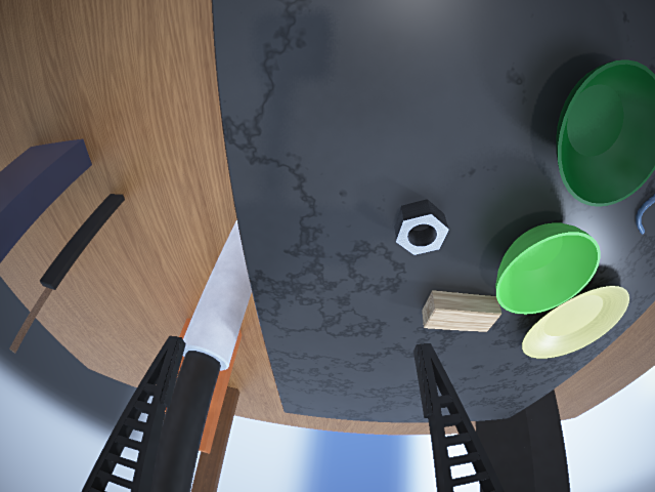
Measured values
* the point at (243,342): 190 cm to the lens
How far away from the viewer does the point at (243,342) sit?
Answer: 190 cm
